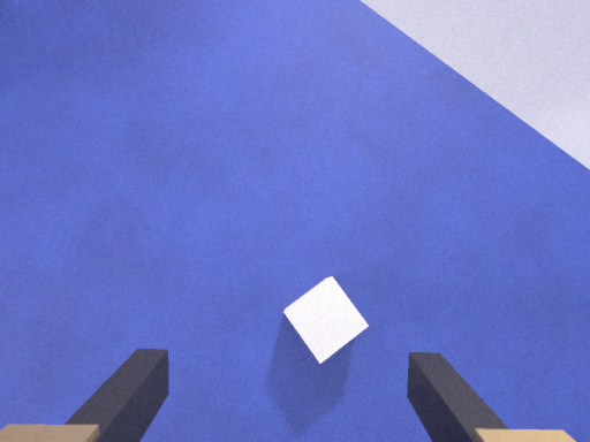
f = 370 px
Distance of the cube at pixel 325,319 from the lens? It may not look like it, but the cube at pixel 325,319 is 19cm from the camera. 19cm
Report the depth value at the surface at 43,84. around 24cm
